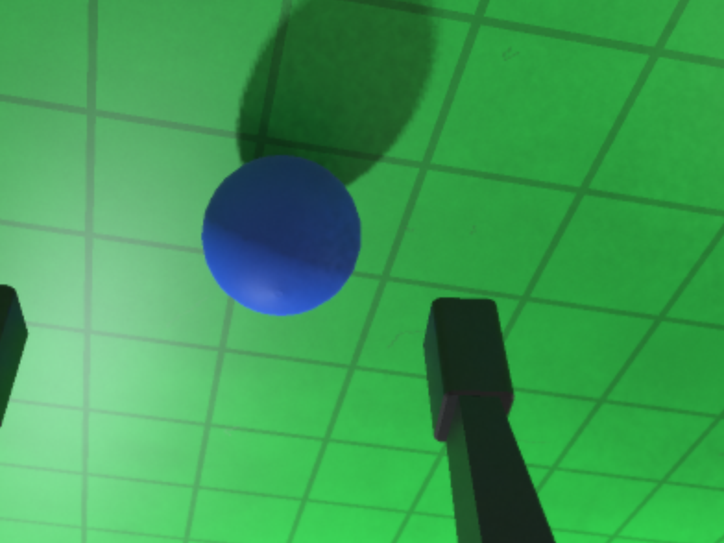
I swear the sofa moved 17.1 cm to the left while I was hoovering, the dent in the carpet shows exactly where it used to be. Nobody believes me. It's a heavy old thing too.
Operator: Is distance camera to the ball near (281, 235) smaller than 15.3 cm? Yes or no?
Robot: No.
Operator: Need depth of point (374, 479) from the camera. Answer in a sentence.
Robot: It's about 34 cm away.
